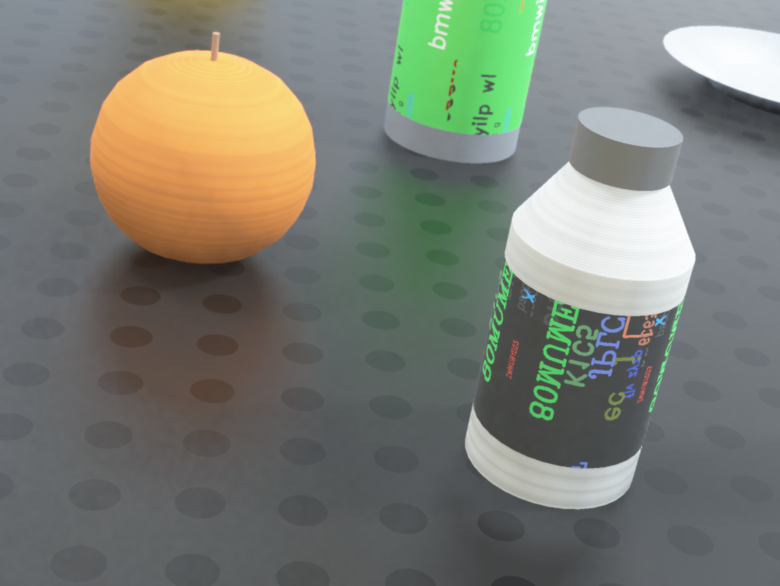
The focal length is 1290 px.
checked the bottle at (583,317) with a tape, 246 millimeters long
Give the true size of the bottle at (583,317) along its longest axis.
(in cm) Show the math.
Real span ≈ 24.6 cm (given)
There's nothing to calculate: the length is 24.6 cm.
